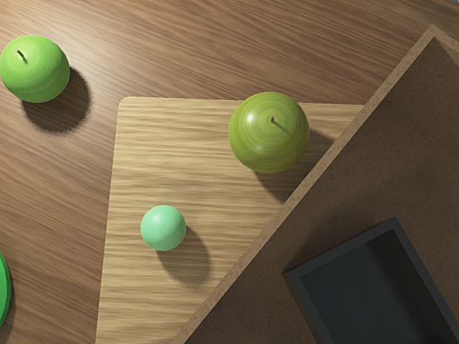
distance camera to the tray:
0.409 meters.
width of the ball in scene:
0.037 meters.
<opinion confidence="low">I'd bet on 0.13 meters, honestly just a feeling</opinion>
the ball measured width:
0.037 meters.
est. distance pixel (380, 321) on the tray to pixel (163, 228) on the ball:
0.204 meters.
